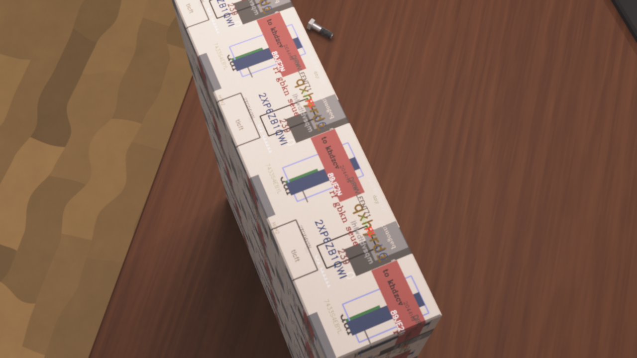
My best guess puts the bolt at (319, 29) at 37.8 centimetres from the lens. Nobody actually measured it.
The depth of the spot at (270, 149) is 38 centimetres.
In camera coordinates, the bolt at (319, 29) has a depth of 73.5 centimetres.
